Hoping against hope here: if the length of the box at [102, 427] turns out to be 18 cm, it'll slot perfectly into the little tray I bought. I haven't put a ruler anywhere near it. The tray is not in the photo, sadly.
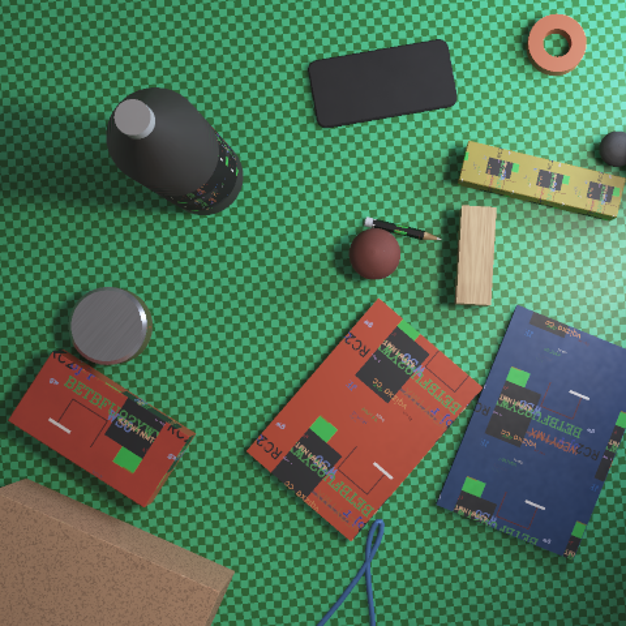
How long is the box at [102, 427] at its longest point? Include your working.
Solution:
Distance from the camera ≈ 113.1 cm
Edges: (33, 383), (171, 471)
Span in the image = √((171 - 33)² + (471 - 383)²) = 164 px
Focal length ≈ 1050 px
Actual span = distance from the camera × span in the image / focal length = 113.1 × 164 / 1050 = 17.7 cm
